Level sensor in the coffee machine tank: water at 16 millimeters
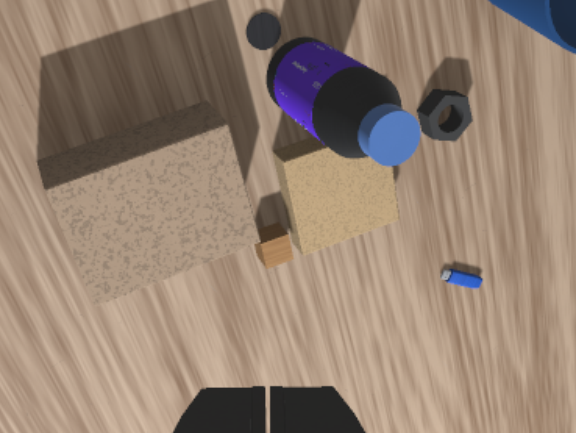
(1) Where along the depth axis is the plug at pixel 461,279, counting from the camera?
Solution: 645 millimeters
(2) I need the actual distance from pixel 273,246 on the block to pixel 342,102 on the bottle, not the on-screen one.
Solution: 147 millimeters
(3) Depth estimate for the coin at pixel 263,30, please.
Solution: 506 millimeters
